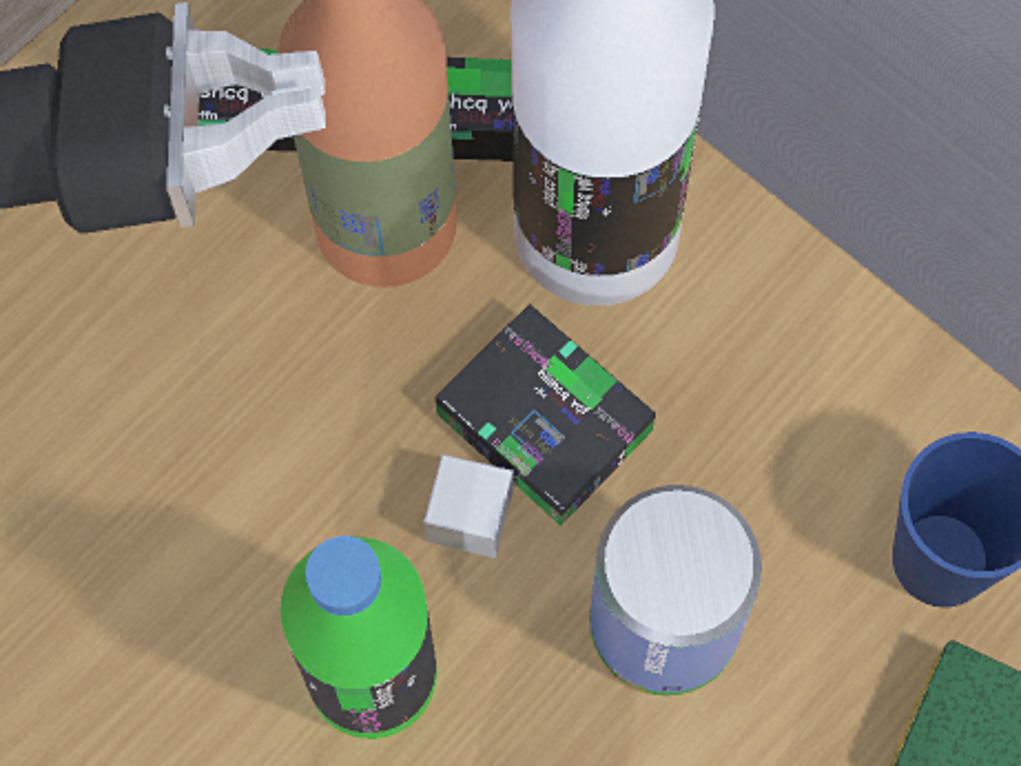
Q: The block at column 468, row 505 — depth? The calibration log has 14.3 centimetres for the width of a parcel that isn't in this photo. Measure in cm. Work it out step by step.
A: Actual span ≈ 3.8 cm
Opposite edges: (430, 496), (505, 515)
Span in the image = sqrt((505 - 430)^2 + (515 - 496)^2) = 77 px
Focal length ≈ 2160 px
Depth = focal length * actual span / span in the image = 2160 * 3.8 / 77 = 106.6 cm
